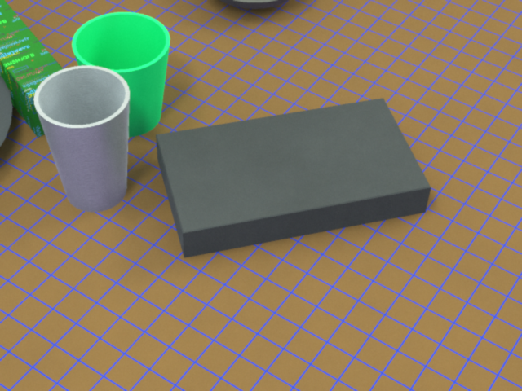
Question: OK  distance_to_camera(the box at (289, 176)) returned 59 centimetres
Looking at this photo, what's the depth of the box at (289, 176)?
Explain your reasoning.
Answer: Distance = 59.0 cm (given)
So the depth is 59.0 cm.
